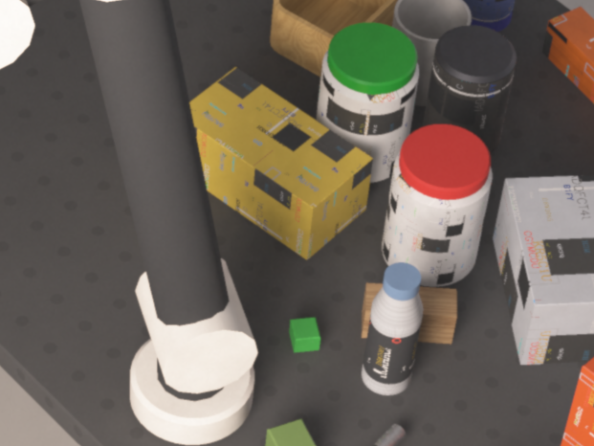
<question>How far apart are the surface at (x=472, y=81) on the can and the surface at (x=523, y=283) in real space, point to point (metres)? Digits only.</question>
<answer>0.21</answer>
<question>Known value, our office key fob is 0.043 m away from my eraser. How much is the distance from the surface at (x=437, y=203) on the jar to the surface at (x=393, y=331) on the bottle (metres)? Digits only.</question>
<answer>0.13</answer>
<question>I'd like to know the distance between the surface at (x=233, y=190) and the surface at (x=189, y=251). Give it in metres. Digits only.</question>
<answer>0.32</answer>
